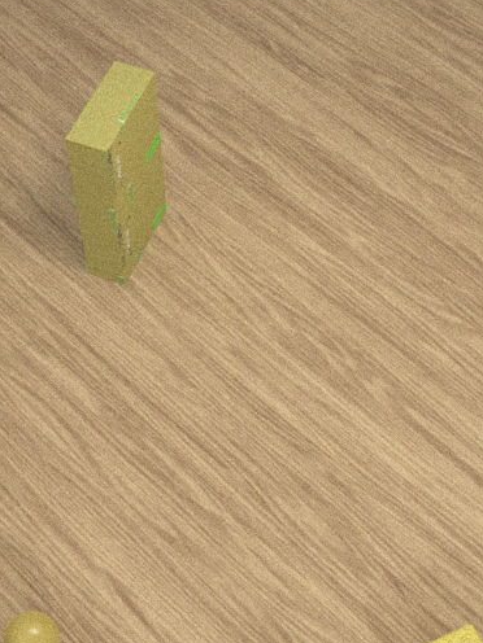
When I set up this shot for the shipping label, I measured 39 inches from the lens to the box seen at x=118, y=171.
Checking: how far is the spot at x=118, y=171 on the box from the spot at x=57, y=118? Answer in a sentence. I get 9.9 inches.
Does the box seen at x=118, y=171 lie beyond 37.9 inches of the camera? yep
